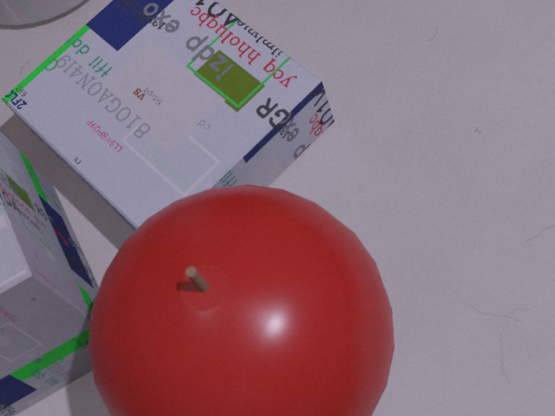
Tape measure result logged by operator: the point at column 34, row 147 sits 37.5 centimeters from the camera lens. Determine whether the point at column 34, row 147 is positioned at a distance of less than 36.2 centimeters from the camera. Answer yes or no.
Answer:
no
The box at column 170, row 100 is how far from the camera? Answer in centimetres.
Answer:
33.3 centimeters
